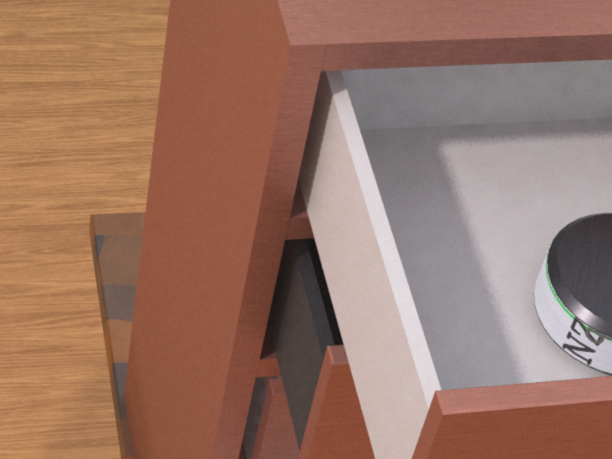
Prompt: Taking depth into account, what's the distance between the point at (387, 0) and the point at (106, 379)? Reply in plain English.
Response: A straight line from the point at (387, 0) to the point at (106, 379) would be 179cm long.

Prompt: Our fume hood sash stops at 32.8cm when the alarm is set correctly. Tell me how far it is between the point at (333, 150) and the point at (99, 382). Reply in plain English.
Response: Taking depth into account, the point at (333, 150) and the point at (99, 382) are 175.8cm apart.

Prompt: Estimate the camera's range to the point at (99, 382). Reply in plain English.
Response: The depth at the point at (99, 382) is 253.9cm.

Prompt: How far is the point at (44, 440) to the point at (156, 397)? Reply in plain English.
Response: Straight-line distance, the point at (44, 440) to the point at (156, 397): 125.7cm.

